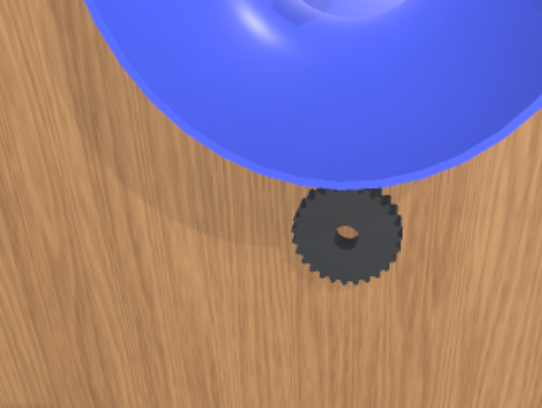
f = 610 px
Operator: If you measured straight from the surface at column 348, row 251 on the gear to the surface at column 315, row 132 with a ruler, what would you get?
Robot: 6 cm
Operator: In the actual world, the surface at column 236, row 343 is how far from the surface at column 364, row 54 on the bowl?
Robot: 16 cm
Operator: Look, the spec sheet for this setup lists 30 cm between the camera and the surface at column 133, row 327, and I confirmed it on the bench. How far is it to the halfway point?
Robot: 15 cm
